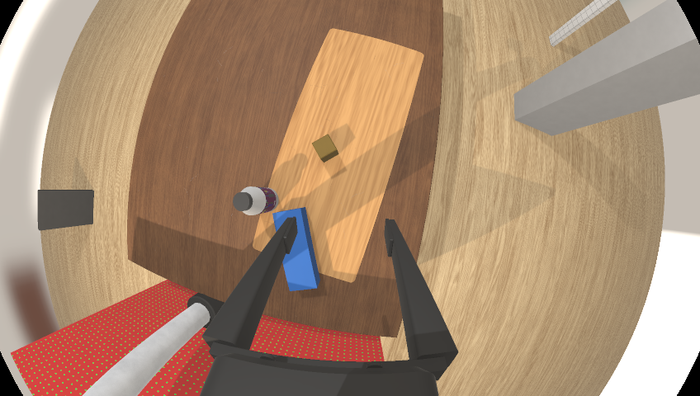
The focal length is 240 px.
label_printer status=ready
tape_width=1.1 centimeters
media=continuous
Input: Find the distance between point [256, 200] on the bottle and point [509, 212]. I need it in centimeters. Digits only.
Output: 137.5
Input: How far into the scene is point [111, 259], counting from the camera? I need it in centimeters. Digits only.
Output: 123.4
